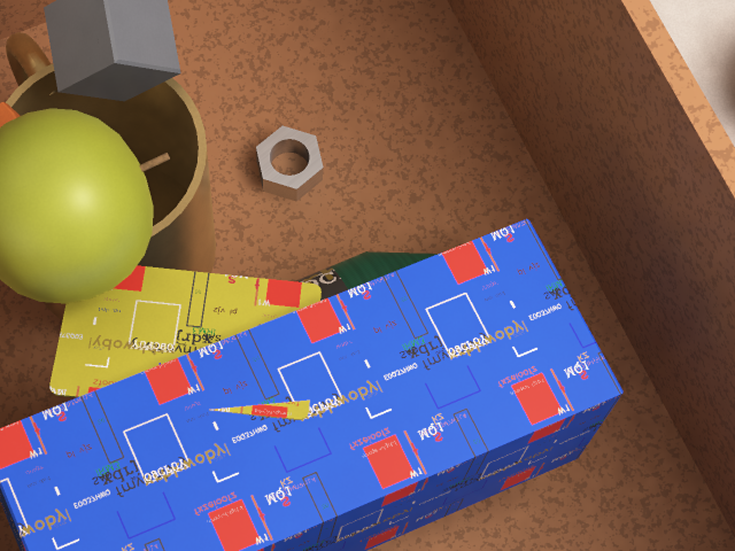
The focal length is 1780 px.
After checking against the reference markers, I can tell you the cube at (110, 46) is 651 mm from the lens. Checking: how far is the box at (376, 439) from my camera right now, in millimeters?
621
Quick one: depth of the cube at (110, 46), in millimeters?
651
